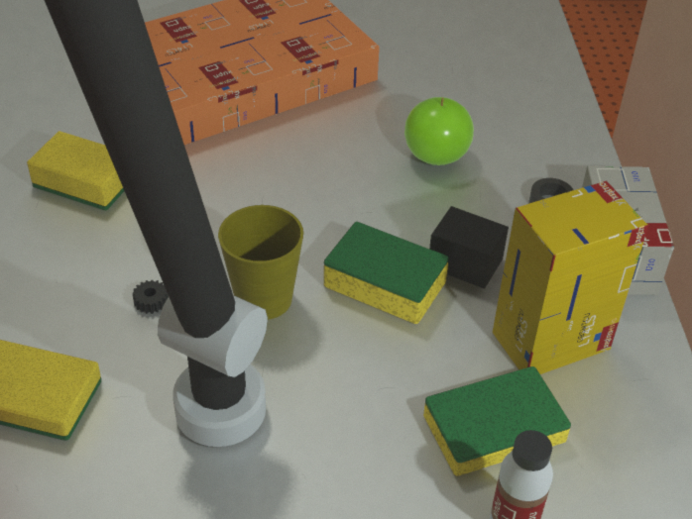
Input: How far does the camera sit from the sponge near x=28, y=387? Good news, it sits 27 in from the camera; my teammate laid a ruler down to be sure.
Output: 27 in, going by the figure you gave.
